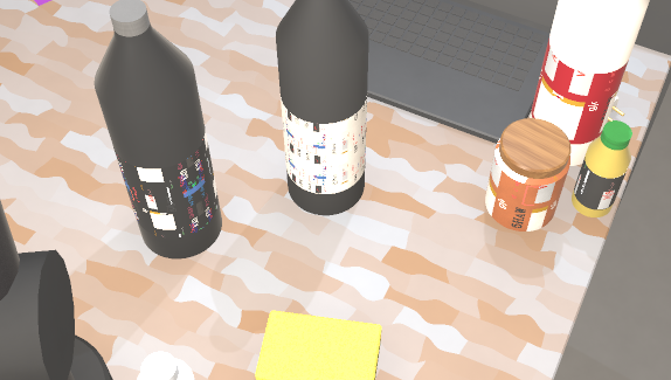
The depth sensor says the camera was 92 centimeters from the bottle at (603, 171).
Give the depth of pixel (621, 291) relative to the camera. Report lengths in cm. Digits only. 201
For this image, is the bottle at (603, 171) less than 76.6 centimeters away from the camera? No.
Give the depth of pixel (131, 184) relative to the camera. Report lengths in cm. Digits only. 86.8
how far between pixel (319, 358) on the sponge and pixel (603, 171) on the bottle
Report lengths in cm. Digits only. 35.7
